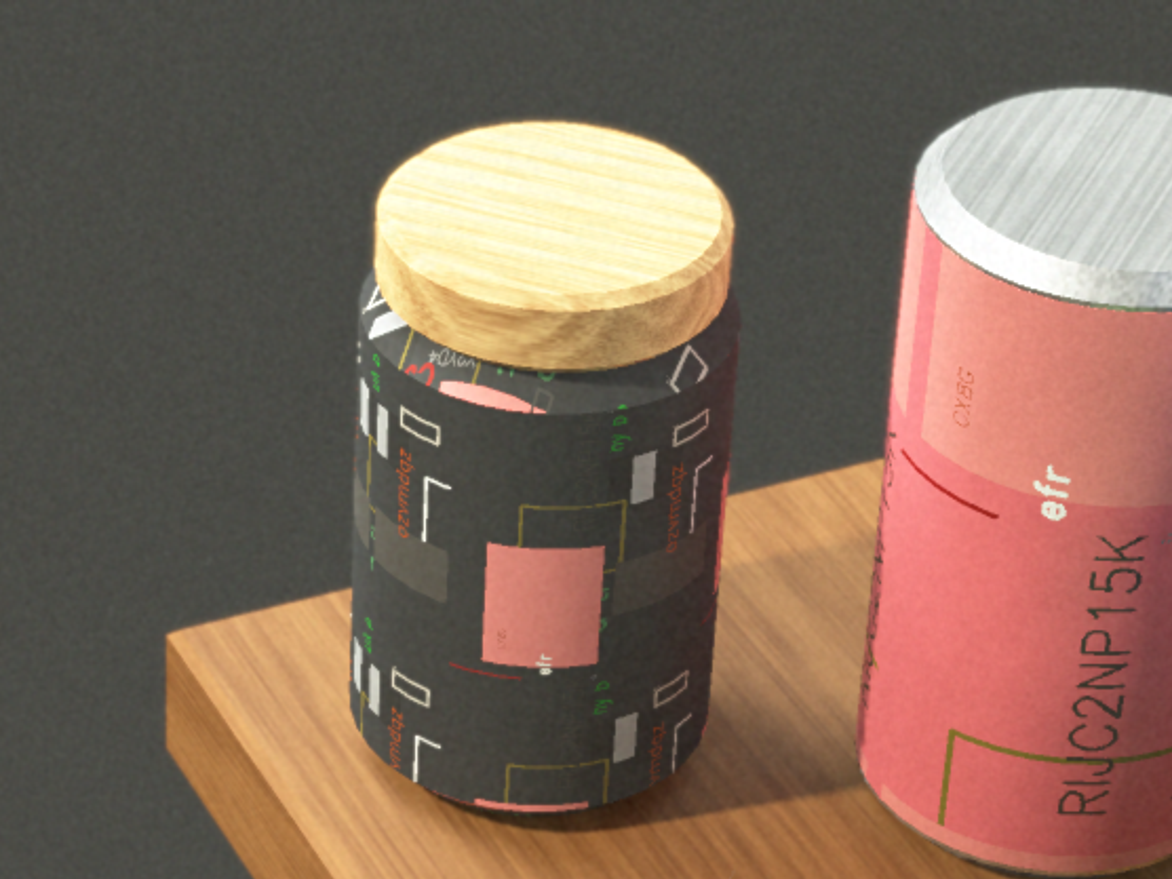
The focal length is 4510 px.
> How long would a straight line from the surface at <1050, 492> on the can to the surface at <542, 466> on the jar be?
3.2 in
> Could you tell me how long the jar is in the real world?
4.7 in
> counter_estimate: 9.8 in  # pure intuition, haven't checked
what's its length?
4.7 in
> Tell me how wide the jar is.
2.5 in
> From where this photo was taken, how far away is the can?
28.5 in
